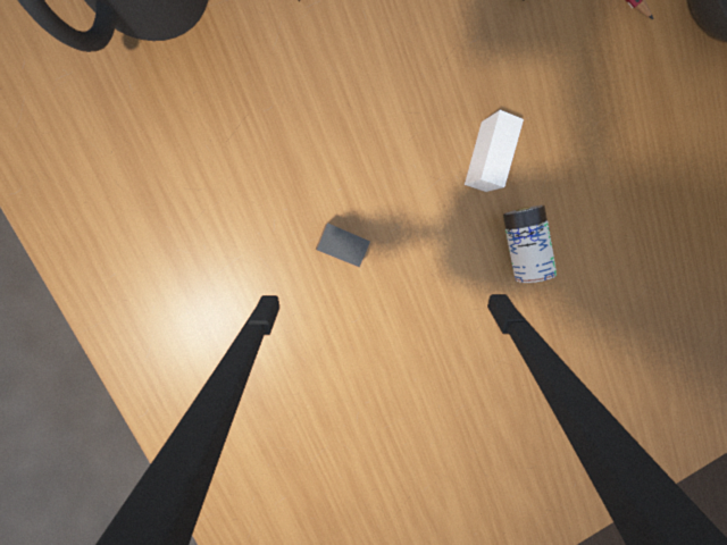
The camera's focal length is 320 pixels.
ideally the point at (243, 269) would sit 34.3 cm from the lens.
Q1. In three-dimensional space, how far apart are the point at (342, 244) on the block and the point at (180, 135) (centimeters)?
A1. Somewhere around 14.2 cm.

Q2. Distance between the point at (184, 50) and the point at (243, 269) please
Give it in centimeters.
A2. About 16.2 cm apart.

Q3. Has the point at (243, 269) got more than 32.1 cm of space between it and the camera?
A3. no

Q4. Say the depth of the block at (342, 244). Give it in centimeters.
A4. Approximately 24.4 cm.

